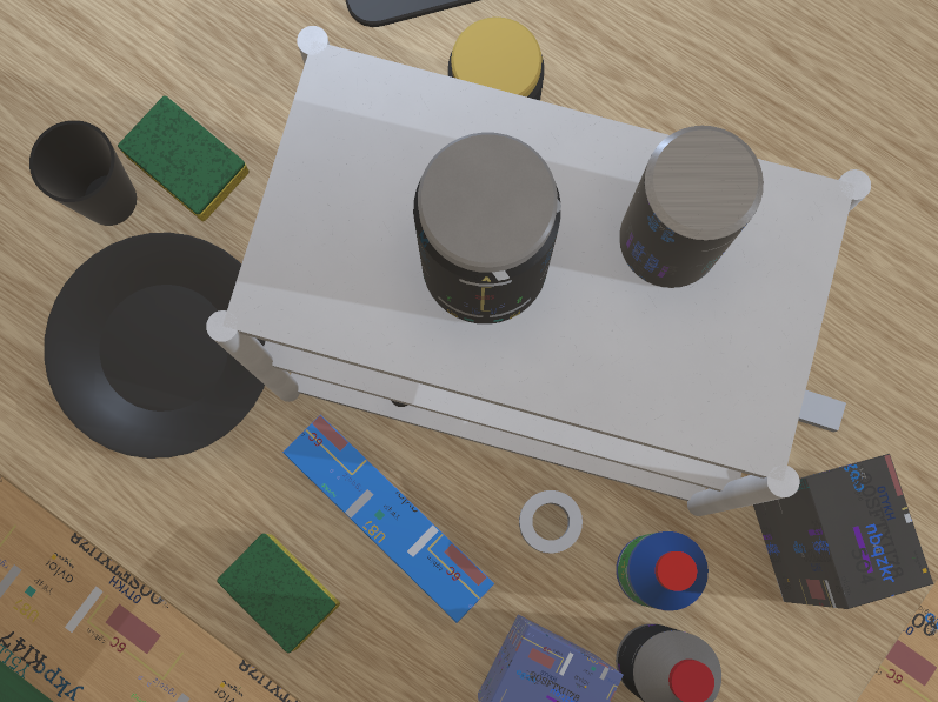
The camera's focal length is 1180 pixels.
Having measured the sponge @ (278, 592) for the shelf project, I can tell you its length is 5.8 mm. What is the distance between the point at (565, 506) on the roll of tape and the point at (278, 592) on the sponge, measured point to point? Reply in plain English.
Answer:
About 252 mm, straight-line.
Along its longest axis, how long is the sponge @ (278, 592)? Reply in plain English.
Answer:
I think there's been a mix-up: it looks like 88 mm, not 5.8 mm.
